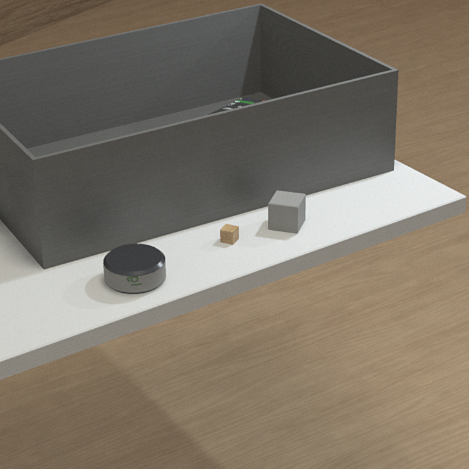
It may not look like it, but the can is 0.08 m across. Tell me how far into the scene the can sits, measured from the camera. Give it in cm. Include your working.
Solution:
True size = 8.0 cm (given)
Edge pixels: (103, 268), (165, 268)
Apparent size = 165 - 103 = 62 px
Focal length ≈ 1220 px
Depth = focal length × true size / apparent size = 1220 × 8.0 / 62 = 157.4 cm
